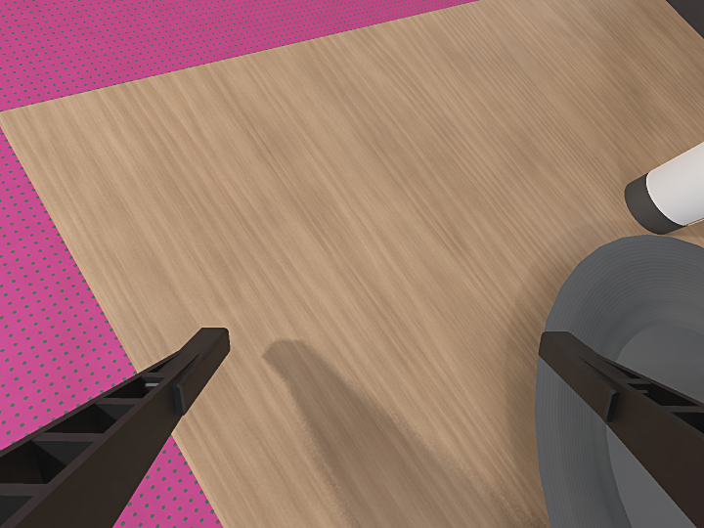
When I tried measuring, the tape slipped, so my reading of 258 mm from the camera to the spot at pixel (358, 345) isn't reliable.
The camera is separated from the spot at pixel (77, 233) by 134 mm.
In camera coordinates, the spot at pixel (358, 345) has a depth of 149 mm.
